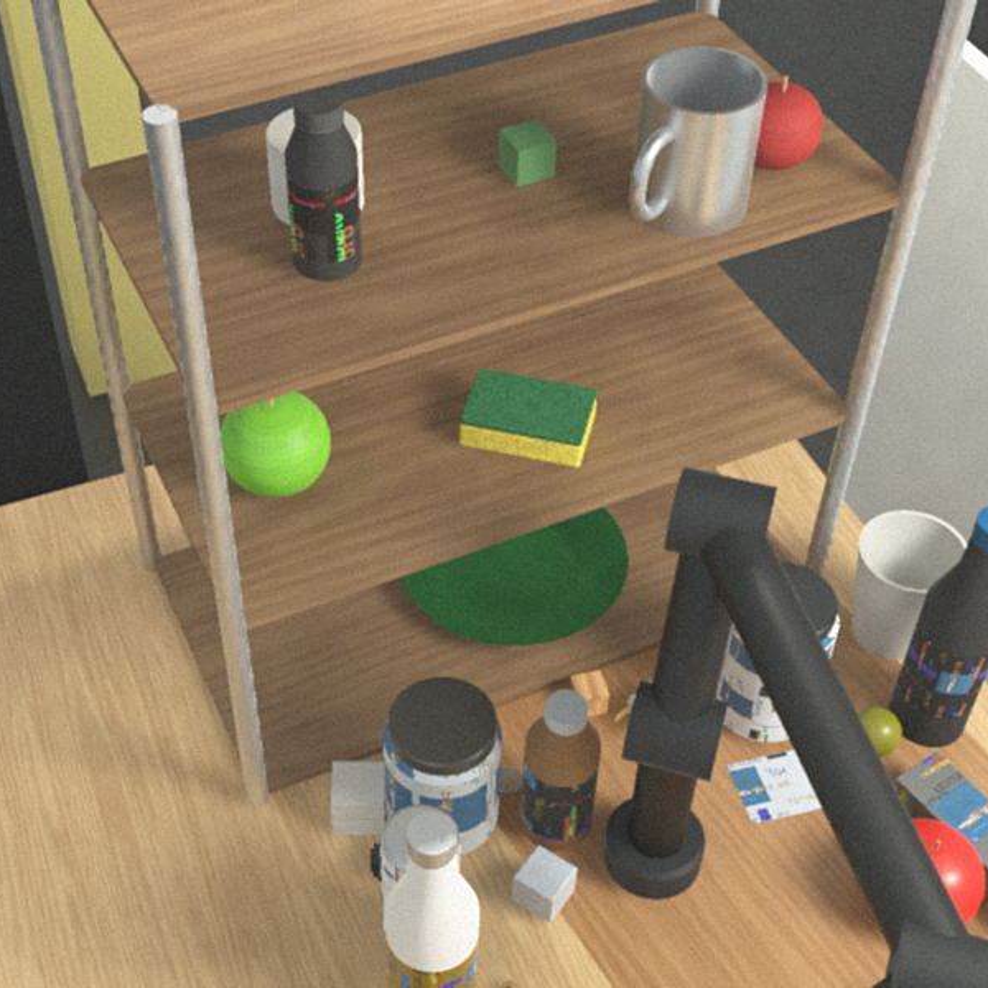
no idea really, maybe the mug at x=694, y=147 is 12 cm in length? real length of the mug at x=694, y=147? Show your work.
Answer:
Distance ≈ 104.9 cm
Endpoints: (682, 235), (709, 46)
Span in pixels = √((709 - 682)² + (235 - 46)²) = 191 px
Focal length ≈ 1630 px
Actual span = distance × span in pixels / focal length = 104.9 × 191 / 1630 = 12.3 cm
